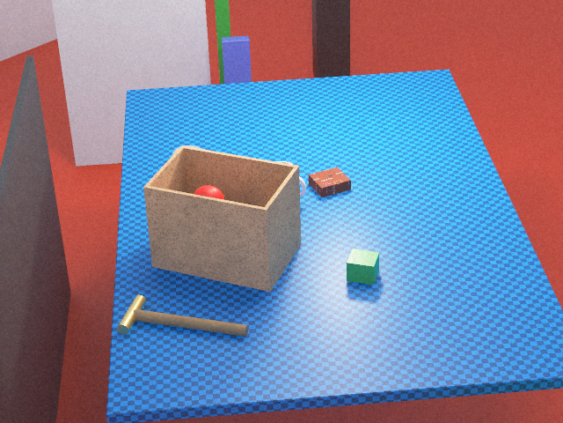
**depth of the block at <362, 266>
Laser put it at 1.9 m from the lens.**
1.9 m

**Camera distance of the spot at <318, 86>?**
approx. 2.53 m

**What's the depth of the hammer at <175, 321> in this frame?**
approx. 1.82 m

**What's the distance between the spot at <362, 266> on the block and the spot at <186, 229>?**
approx. 0.29 m

